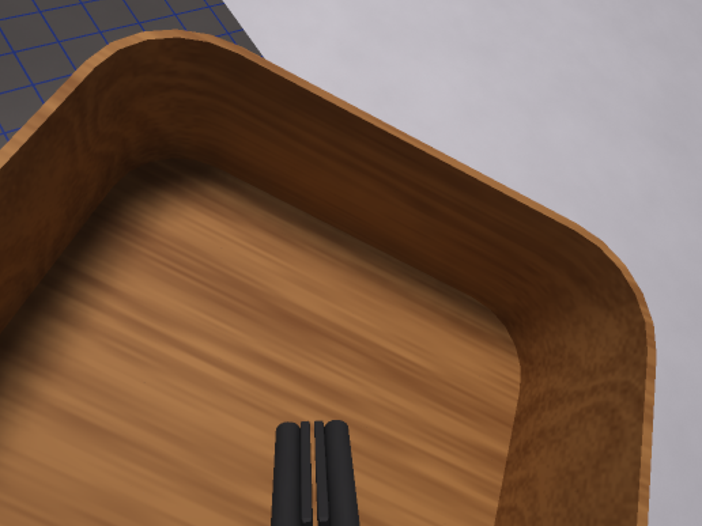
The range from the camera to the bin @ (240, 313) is 9.1 inches.
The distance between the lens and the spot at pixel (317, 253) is 10.1 inches.
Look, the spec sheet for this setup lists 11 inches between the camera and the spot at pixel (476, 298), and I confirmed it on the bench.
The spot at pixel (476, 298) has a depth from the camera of 11 inches.
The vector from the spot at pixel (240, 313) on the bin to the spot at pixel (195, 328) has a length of 0.8 inches.
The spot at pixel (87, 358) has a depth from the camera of 8.1 inches.
